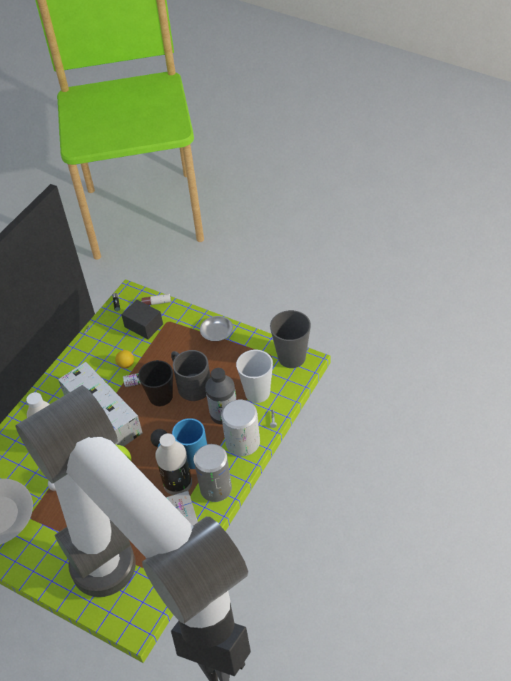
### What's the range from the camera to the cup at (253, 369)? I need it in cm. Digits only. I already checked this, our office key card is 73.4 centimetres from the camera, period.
200

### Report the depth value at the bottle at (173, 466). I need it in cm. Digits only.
177

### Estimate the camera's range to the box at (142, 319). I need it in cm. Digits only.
212

